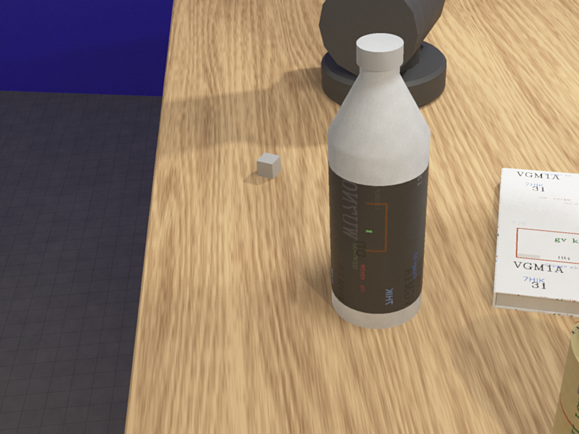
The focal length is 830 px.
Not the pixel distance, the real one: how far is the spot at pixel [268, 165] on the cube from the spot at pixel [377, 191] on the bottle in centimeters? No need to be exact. 26
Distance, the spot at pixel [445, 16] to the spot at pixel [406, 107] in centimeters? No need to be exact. 63
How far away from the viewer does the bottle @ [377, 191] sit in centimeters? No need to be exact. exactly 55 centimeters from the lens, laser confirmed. 55
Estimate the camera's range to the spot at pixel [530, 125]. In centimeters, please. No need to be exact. 86
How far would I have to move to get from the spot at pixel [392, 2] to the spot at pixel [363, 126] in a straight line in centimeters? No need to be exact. 34
